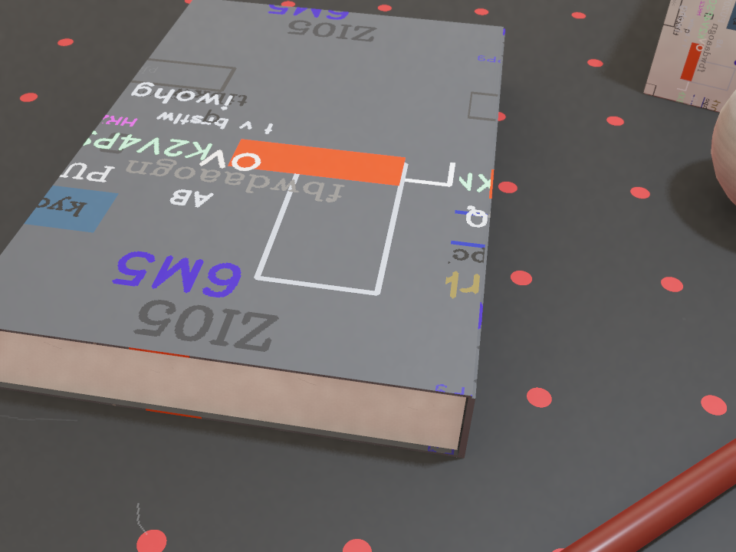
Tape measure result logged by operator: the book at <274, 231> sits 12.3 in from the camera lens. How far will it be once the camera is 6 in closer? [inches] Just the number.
6.3

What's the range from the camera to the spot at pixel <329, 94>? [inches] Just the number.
15.3

